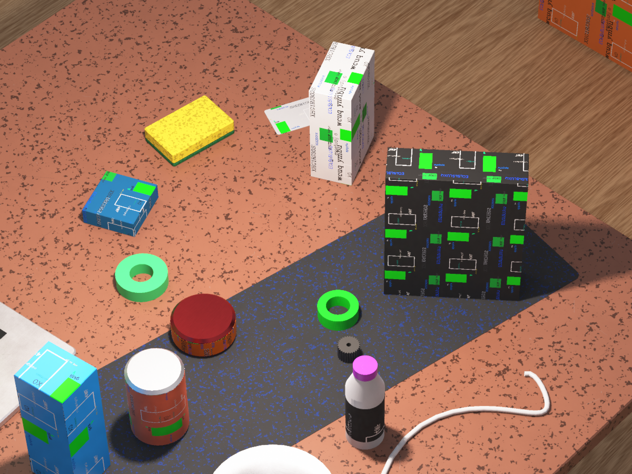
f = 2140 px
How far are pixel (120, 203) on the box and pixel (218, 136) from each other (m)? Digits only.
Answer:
0.19
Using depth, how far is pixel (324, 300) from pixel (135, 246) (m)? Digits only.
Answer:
0.28
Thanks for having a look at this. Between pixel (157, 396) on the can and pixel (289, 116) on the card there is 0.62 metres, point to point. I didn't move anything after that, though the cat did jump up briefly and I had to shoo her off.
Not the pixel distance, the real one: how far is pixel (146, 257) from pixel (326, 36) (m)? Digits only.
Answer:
1.41
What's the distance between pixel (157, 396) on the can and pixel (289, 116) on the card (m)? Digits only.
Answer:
0.62
